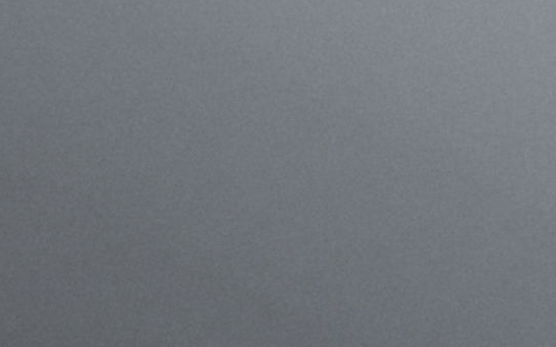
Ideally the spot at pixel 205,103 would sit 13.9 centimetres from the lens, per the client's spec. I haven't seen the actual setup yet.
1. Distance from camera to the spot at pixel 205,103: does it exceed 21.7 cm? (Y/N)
N.
